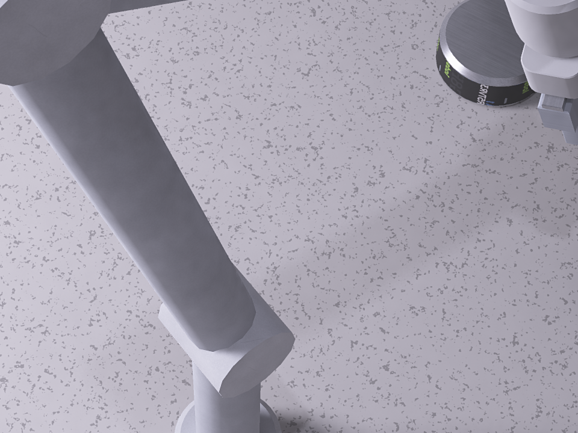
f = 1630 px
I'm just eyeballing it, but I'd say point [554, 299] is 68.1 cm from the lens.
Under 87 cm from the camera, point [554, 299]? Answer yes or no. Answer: no
